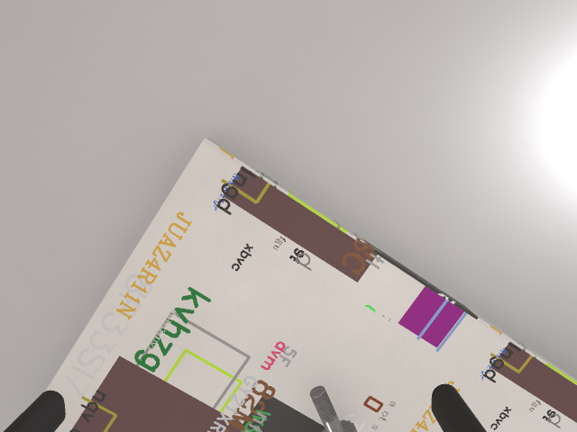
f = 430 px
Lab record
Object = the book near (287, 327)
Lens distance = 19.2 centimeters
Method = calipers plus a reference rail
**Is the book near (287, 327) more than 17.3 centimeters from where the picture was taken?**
yep

